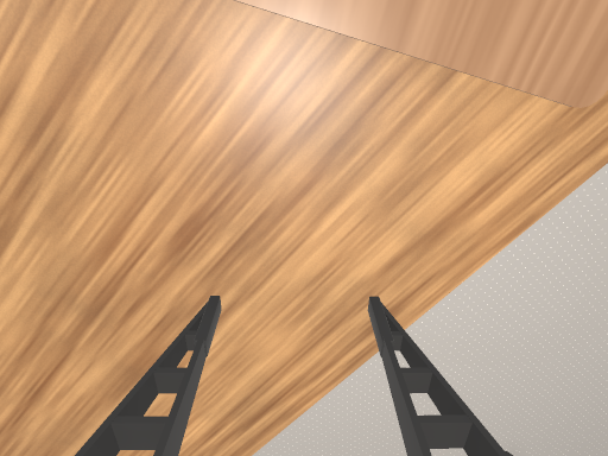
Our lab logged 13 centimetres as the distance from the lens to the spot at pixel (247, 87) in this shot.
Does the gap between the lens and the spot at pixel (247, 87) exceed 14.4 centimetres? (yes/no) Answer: no
